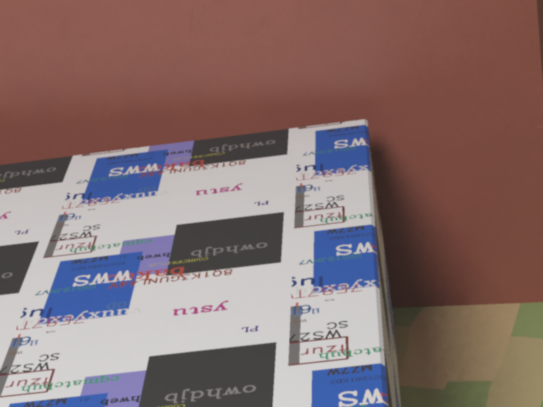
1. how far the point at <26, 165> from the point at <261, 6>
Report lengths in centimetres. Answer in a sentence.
Measured point to point, the point at <26, 165> and the point at <261, 6> are 7.9 cm apart.
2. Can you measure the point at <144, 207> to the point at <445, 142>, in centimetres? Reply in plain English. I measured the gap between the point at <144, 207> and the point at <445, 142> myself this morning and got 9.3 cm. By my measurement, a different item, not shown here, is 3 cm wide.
Straight-line distance, the point at <144, 207> to the point at <445, 142>: 9.3 cm.
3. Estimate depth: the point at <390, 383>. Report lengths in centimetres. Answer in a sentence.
Seen from the camera, the point at <390, 383> lies at a depth of 30.7 cm.
